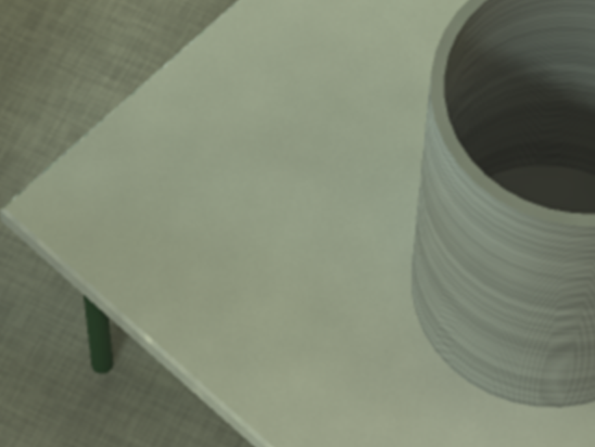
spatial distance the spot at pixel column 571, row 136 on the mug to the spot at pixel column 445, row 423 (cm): 8
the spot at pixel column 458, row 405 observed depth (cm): 77
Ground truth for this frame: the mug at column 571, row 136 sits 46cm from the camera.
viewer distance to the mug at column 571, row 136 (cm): 46
